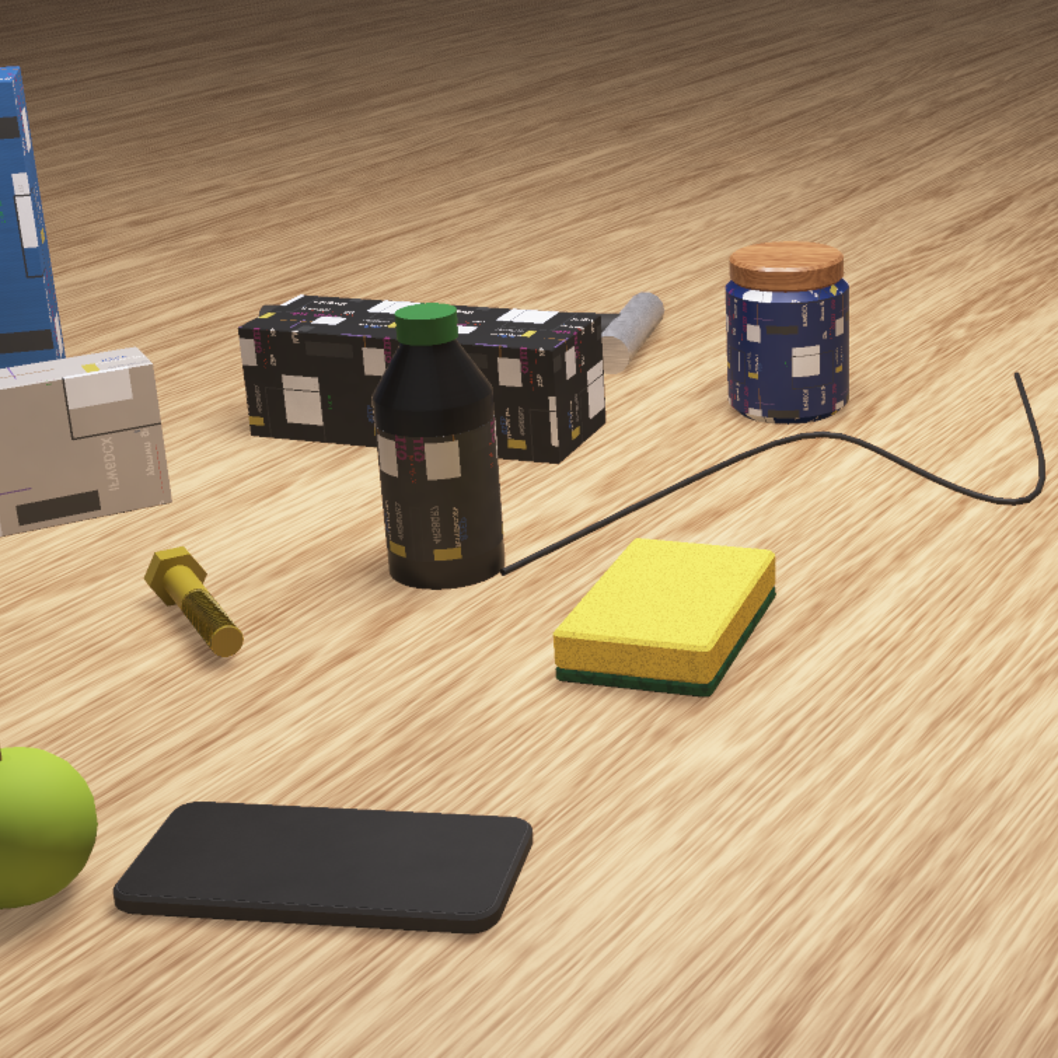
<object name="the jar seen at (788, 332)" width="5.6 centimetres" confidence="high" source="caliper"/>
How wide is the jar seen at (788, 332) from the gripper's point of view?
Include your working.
Real size ≈ 5.6 cm (from the question)
No estimate is needed, so the answer is 5.6 cm.
